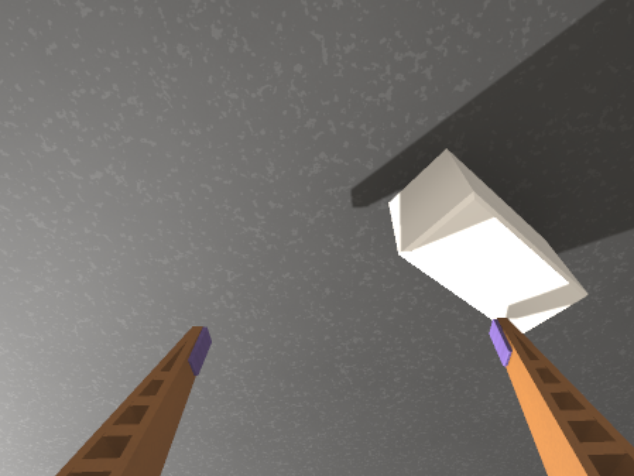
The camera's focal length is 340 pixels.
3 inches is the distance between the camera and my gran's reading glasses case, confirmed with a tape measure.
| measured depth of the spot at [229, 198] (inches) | 6 |
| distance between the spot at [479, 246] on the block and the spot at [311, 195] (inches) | 3 |
